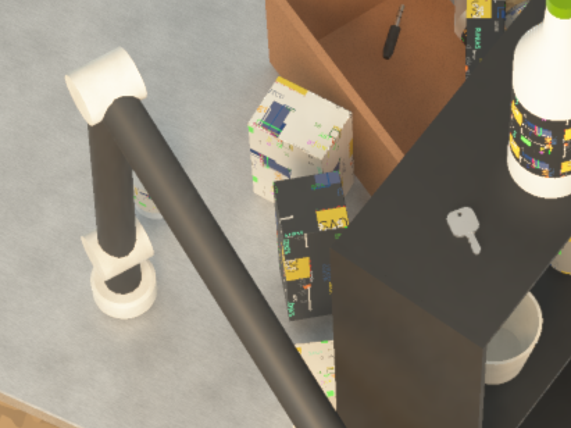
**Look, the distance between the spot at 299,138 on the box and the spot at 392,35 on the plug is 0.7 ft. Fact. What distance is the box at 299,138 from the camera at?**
Roughly 9.2 ft.

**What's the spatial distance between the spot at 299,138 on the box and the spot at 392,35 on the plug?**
0.7 ft.

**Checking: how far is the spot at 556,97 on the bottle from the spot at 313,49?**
Roughly 2.1 ft.

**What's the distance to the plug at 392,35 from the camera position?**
Roughly 9.7 ft.

